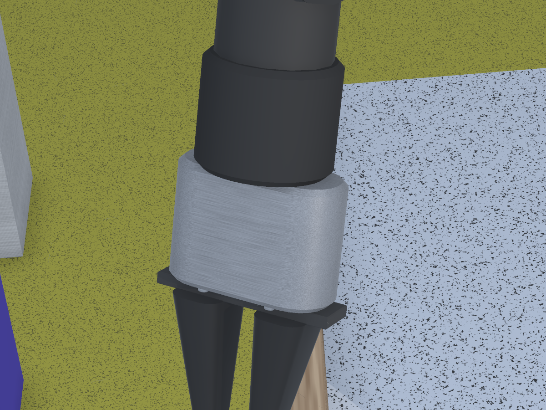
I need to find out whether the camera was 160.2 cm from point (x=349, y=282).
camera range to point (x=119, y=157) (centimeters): 267.6
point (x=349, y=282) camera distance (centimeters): 122
